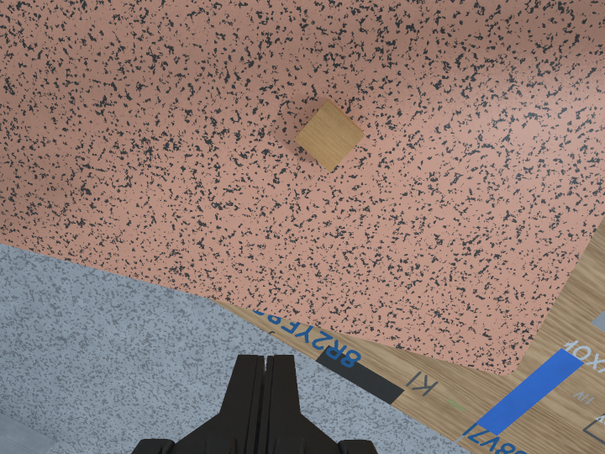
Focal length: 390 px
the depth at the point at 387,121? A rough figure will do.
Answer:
13 inches.
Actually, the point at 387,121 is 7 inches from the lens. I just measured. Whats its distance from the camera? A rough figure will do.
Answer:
7 inches.
